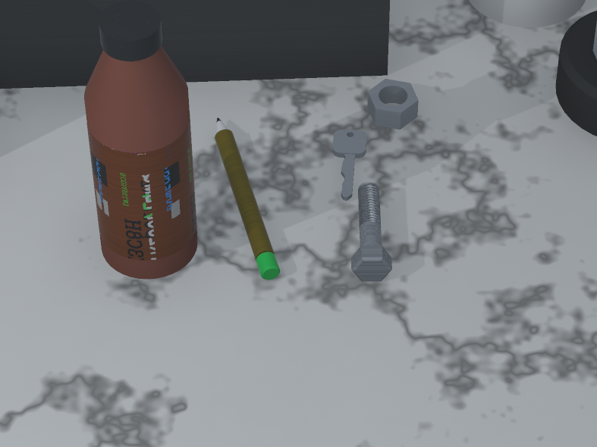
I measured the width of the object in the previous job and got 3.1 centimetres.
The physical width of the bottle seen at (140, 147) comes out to 5.1 centimetres.
